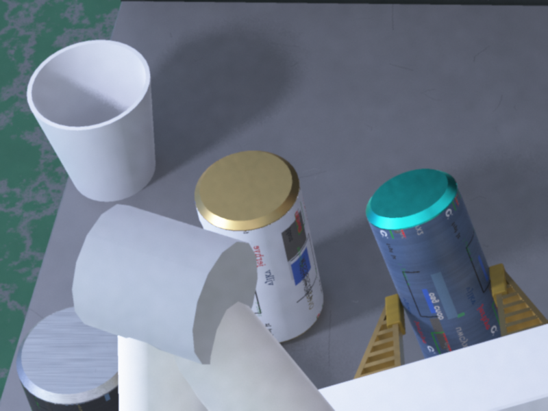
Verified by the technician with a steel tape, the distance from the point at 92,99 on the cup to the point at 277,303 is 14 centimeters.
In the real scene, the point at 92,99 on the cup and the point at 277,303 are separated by 14 centimeters, point to point.
